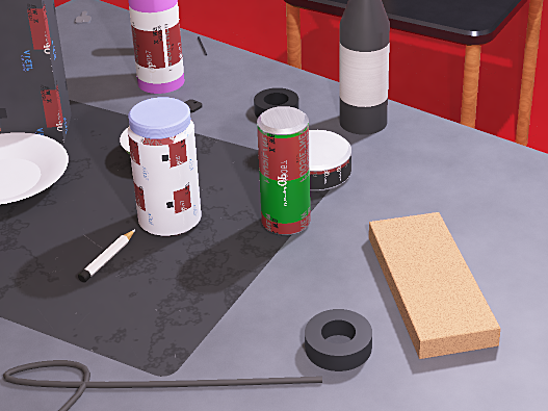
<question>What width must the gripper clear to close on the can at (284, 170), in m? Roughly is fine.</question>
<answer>0.05 m.</answer>
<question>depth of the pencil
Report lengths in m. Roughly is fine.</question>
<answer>1.07 m.</answer>
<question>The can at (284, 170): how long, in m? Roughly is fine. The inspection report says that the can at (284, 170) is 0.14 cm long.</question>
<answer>That 0.14 cm doesn't fit this picture. I'd estimate 0.14 m.</answer>
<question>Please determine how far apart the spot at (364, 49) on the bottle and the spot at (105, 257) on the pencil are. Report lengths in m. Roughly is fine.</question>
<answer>0.39 m.</answer>
